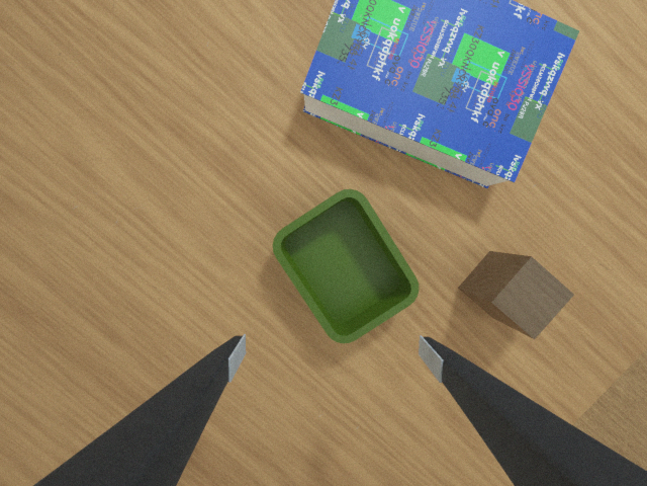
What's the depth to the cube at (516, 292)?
approximately 18.5 cm

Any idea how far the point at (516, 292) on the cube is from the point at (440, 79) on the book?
approximately 16.9 cm

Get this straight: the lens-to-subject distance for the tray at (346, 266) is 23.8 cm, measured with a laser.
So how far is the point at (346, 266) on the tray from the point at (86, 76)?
approximately 29.5 cm

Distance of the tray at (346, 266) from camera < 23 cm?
no

